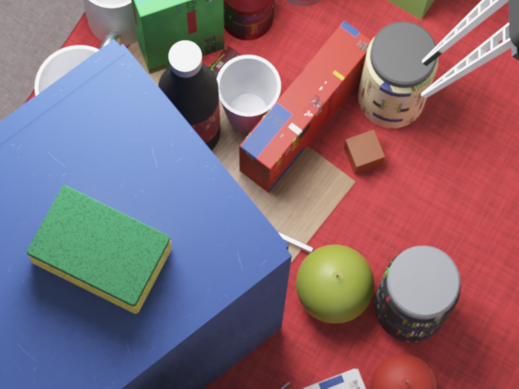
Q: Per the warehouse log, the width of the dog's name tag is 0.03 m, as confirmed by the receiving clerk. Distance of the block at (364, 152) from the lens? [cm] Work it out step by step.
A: Physical size ≈ 3.6 cm
Opposite edges: (347, 158), (380, 146)
Size in pixels = sqrt((380 - 347)^2 + (158 - 146)^2) = 35 px
Focal length ≈ 1580 px
Distance from the camera = focal length * physical size / size in pixels = 1580 * 3.6 / 35 = 162.5 cm
